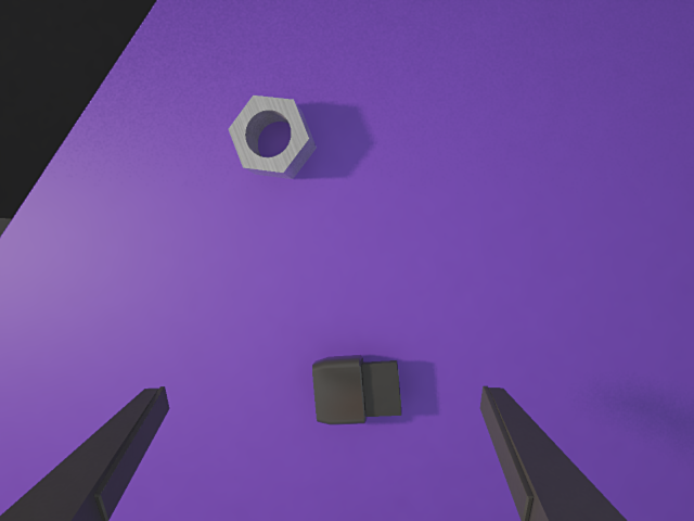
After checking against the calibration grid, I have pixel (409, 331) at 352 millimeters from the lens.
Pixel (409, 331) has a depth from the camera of 352 millimeters.
